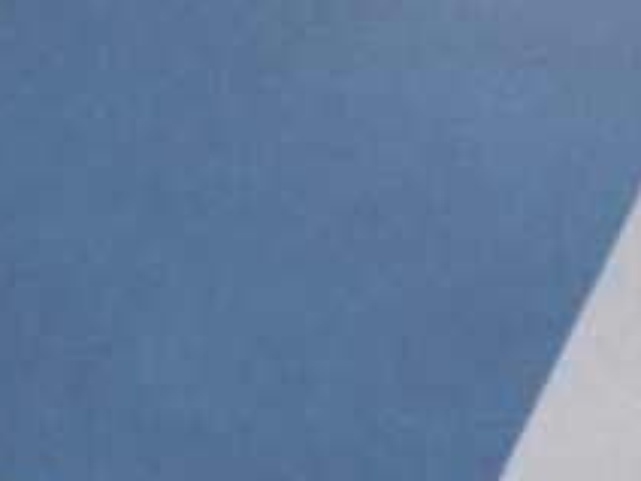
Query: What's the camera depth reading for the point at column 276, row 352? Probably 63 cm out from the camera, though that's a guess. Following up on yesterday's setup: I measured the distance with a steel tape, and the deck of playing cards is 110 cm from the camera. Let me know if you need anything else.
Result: ~52.8 cm.
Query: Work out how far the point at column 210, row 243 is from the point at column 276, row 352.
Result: ~5.7 cm.
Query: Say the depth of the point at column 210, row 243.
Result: ~50 cm.
